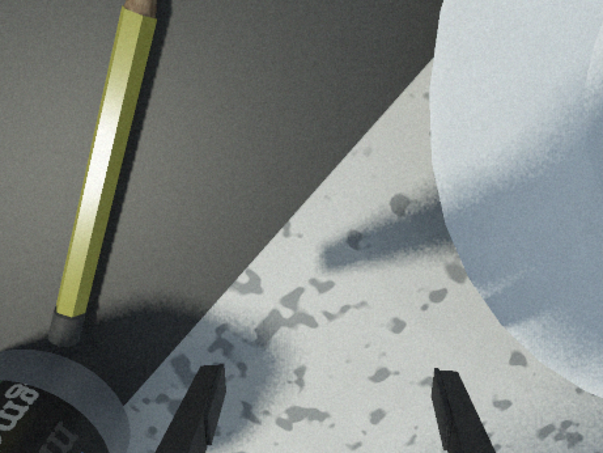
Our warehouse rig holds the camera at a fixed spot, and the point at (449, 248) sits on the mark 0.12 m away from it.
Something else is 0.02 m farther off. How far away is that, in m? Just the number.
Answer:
0.14
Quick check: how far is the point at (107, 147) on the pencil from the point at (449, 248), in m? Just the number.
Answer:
0.077
